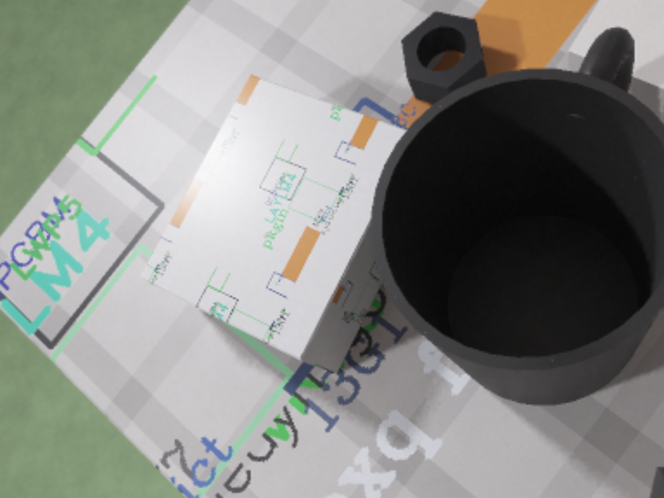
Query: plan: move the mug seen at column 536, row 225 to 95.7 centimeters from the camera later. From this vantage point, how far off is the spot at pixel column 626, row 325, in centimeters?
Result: ~13.9 centimeters
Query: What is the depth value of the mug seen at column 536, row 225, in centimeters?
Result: ~25.1 centimeters
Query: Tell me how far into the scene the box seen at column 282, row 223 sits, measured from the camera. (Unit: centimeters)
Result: ~24.9 centimeters
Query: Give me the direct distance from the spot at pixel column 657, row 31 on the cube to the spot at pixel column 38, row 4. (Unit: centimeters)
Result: ~191.5 centimeters
